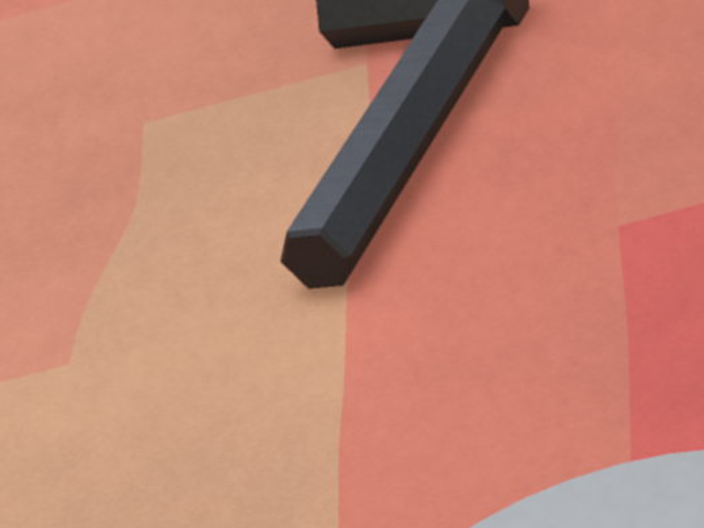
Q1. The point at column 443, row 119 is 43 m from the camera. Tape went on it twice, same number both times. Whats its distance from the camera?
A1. It looks closer to 43 centimeters, so I'd double-check that 43 m.

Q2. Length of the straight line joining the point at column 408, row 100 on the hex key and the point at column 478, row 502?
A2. 8 centimeters

